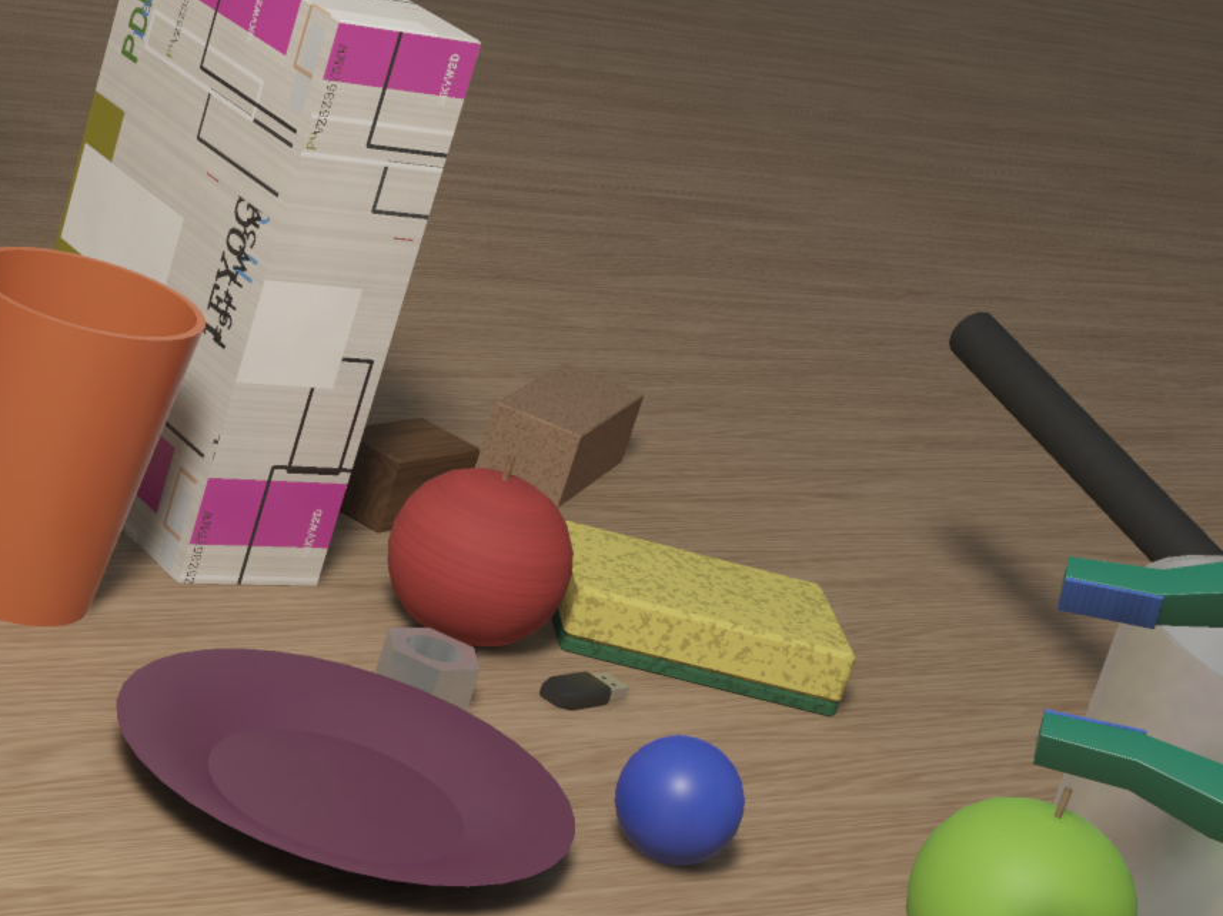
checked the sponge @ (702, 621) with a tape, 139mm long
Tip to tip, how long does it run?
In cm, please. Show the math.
Physical size ≈ 13.9 cm, as given
No estimate is needed, so the answer is 13.9 cm.
